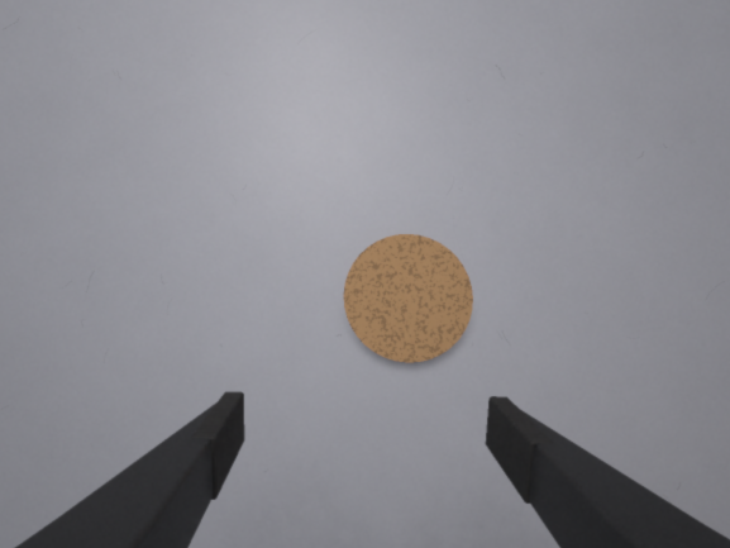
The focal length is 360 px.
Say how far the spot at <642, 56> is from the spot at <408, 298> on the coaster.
0.257 m.
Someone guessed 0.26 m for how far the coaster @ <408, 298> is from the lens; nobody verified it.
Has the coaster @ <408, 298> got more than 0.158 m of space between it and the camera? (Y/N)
Y.
